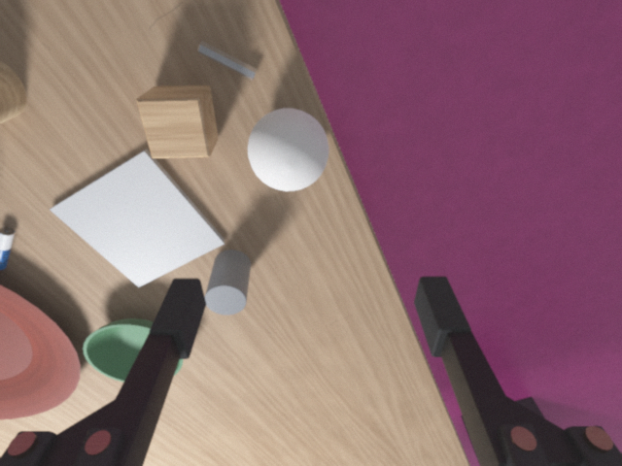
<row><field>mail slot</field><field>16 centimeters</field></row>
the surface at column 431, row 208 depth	139 centimeters
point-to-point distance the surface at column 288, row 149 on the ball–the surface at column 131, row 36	13 centimeters
